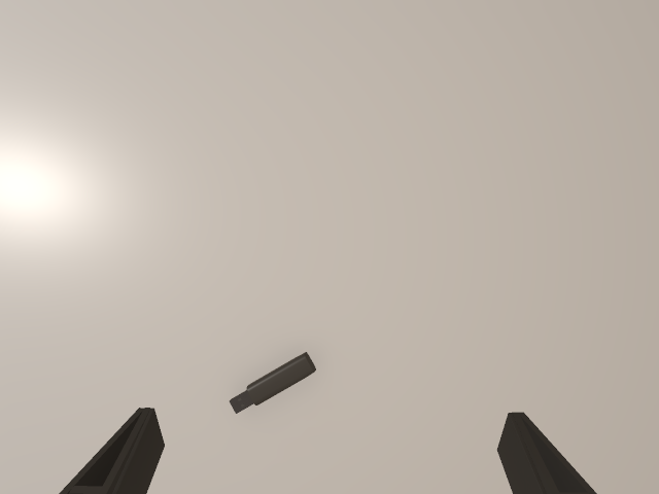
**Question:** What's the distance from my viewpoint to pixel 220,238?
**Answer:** ~25.2 cm

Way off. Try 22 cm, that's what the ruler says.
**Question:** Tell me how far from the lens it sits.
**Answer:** 22 cm

